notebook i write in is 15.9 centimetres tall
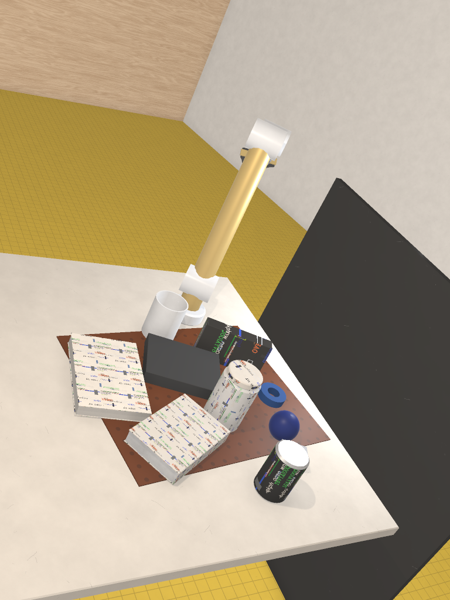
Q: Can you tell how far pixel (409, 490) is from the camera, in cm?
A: Roughly 160.1 cm.
